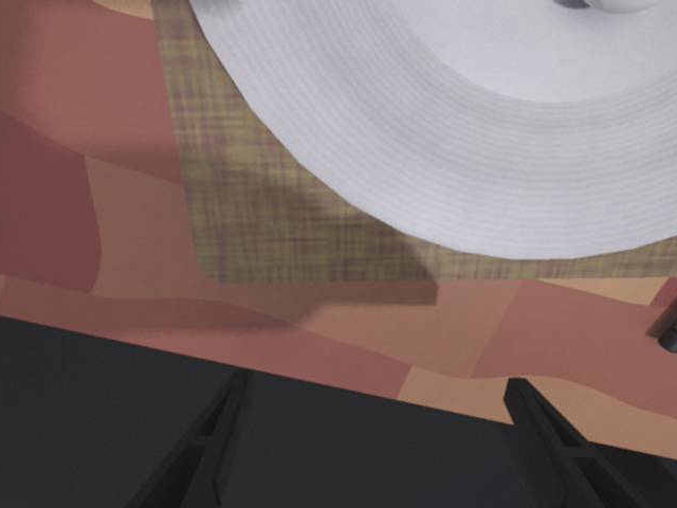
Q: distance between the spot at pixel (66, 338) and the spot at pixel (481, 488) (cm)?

144.5 centimetres

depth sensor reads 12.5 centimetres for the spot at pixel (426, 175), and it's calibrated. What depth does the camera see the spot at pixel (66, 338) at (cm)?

113.2 centimetres

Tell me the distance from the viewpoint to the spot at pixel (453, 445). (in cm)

135.5 centimetres

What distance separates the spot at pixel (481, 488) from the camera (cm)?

146 centimetres

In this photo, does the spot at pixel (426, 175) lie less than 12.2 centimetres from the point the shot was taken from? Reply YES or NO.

NO

